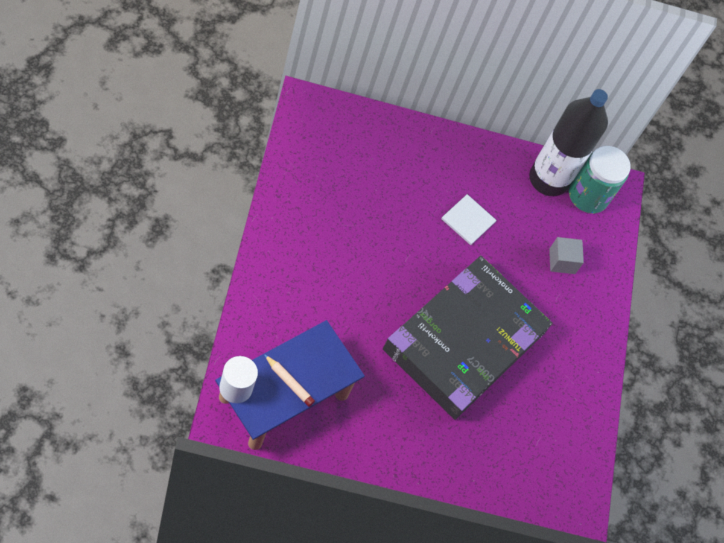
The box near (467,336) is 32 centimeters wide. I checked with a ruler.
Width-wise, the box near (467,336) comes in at 32 centimeters.
